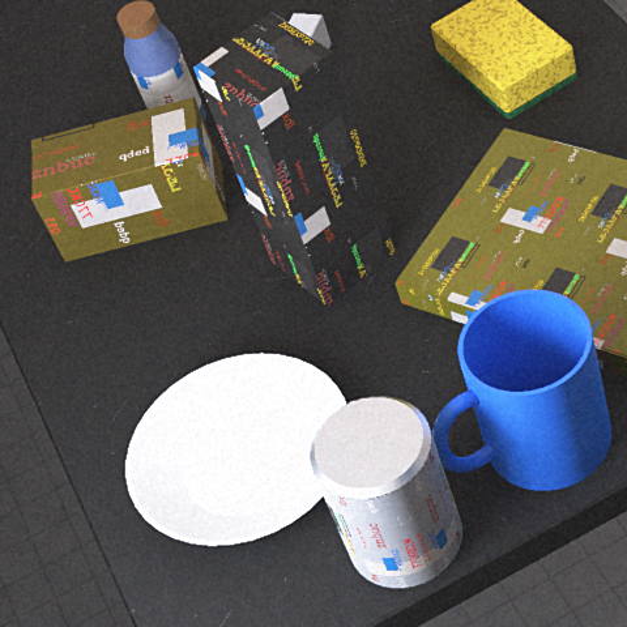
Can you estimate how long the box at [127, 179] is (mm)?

146mm, roughly.

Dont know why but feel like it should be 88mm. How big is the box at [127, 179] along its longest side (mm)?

146mm end to end.

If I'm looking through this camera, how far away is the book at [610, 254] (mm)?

I'd say 1183mm.

